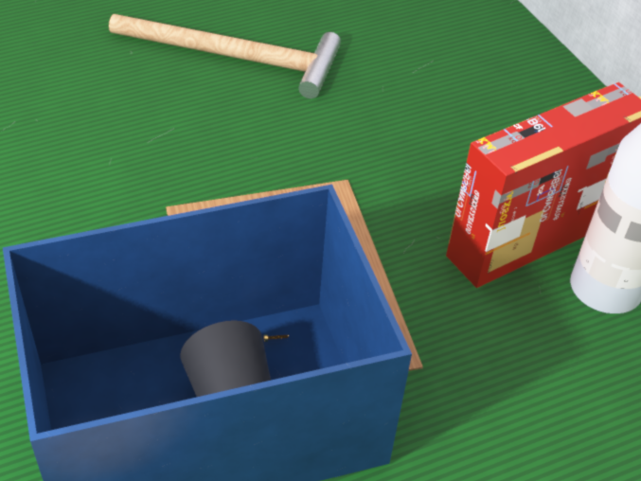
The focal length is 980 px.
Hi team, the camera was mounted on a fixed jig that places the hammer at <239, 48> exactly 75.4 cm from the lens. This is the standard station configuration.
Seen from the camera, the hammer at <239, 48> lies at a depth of 75.4 cm.
